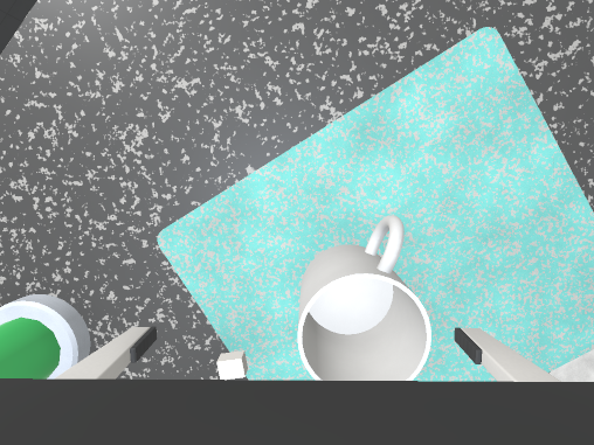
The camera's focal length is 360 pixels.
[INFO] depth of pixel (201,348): 33.8 centimeters
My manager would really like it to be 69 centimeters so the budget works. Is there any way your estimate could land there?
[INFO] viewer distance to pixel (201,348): 33.8 centimeters
